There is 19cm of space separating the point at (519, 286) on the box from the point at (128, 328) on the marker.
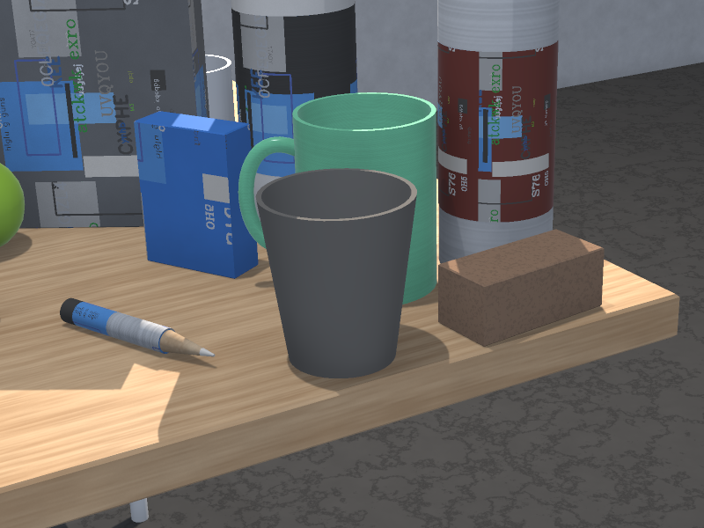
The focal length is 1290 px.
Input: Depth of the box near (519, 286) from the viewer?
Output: It's 61.8cm away.
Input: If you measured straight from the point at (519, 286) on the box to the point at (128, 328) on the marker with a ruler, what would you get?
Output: It's 19cm.
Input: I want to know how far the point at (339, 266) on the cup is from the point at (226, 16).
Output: 275.2cm
